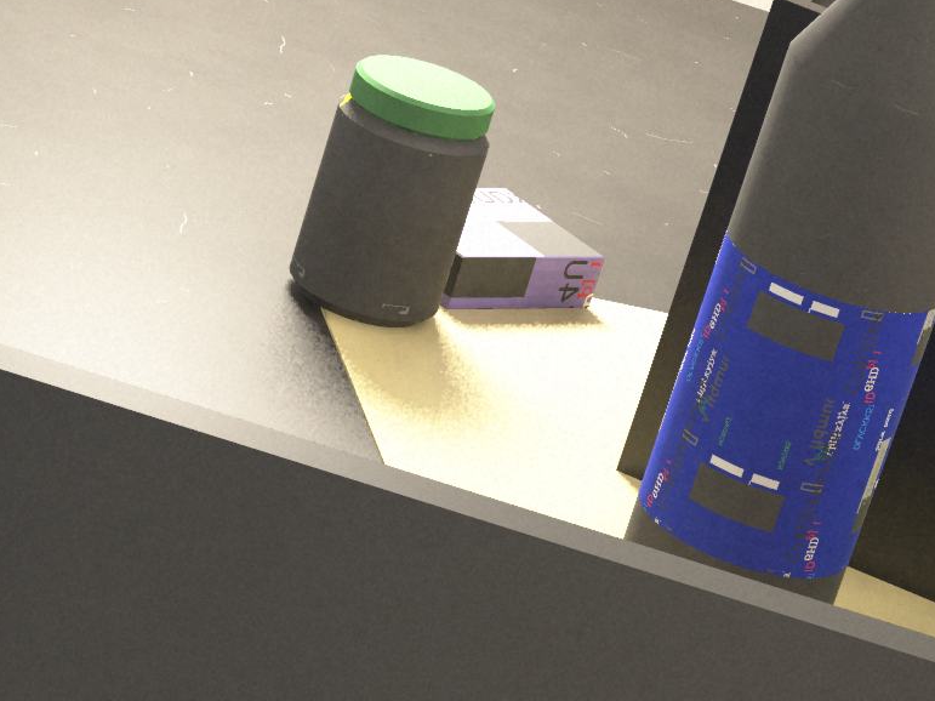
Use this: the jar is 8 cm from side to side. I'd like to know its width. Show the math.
True size ≈ 8.0 cm (as stated)
No estimate is needed, so the answer is 8.0 cm.
